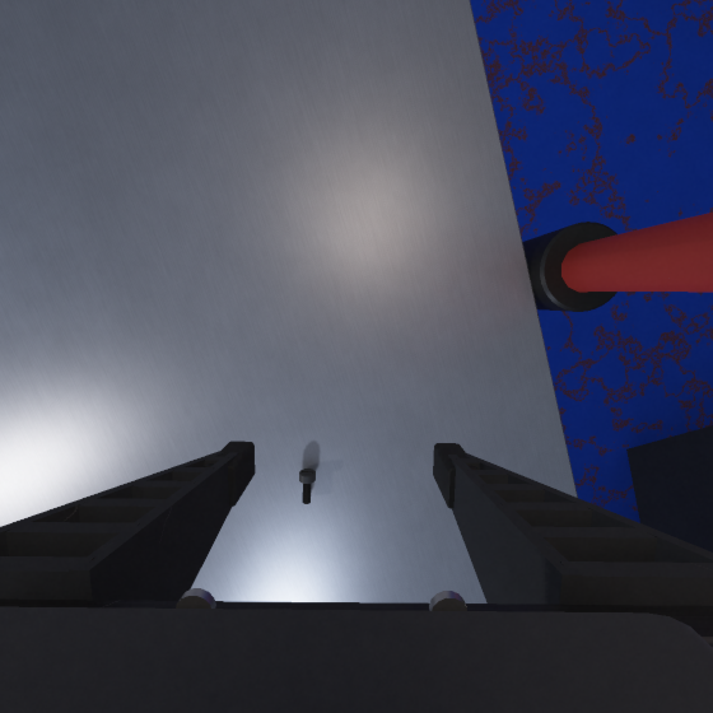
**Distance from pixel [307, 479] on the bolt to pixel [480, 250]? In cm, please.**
31.4

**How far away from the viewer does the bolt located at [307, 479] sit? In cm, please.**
38.9

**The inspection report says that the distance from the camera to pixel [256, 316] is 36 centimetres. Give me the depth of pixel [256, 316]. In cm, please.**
36

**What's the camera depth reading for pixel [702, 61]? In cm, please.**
96.9

